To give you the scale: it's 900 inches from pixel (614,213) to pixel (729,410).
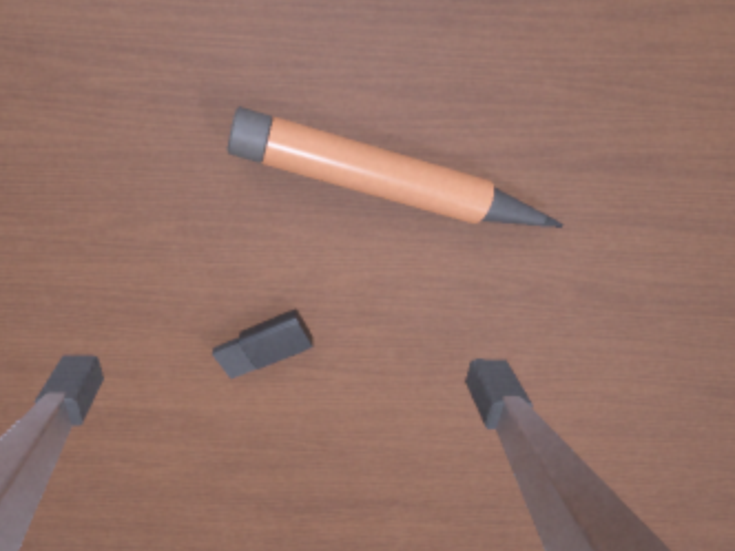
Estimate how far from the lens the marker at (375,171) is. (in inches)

Approx. 7.8 inches.

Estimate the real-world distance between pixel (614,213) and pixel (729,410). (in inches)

Roughly 6.3 inches. The 900 inches figure must have the wrong number or unit.

